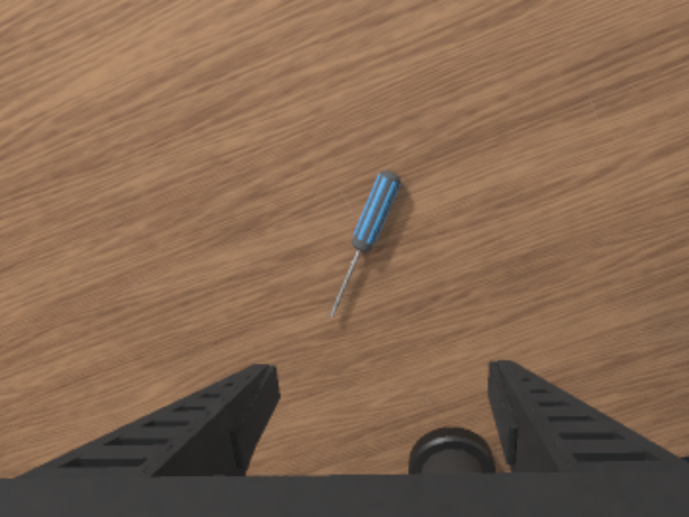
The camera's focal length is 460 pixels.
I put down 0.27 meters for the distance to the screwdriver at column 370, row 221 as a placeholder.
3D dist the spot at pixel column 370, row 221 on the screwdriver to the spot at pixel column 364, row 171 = 0.044 meters
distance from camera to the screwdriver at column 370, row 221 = 0.39 meters
